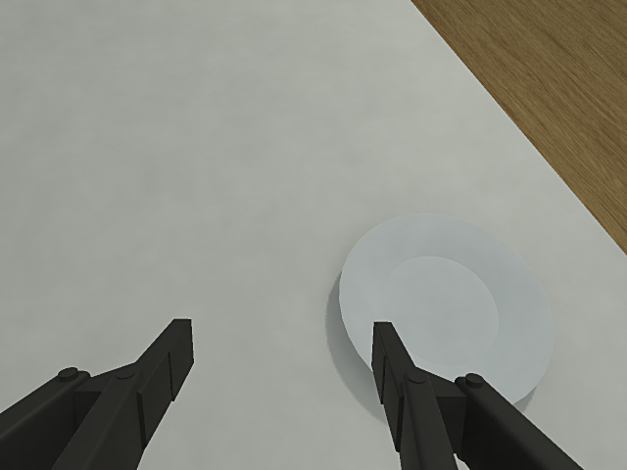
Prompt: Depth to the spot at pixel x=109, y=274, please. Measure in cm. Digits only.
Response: 34.7

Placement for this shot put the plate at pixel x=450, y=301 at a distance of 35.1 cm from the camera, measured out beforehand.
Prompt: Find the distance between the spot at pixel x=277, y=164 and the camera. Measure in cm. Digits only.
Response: 42.6

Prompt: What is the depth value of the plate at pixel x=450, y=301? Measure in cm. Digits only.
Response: 35.1

